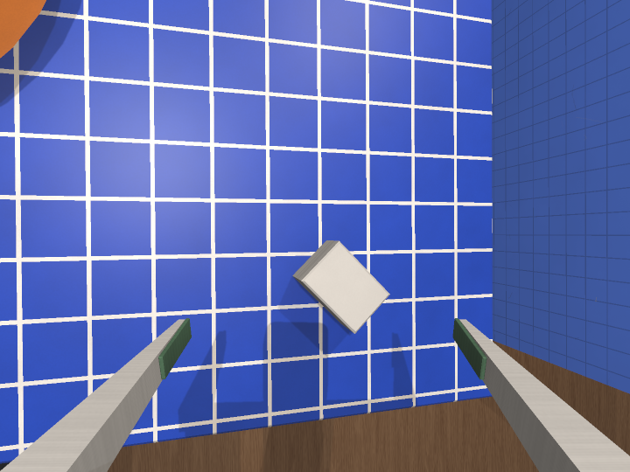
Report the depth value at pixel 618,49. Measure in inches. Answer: about 12 inches
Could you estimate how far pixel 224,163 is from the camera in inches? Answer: about 8.8 inches
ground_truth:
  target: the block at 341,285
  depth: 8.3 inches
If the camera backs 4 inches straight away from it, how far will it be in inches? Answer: 12.3 inches
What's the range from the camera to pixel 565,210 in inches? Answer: about 13.8 inches
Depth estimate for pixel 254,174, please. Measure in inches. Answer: about 8.9 inches
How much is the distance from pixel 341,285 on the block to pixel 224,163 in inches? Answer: about 3.9 inches
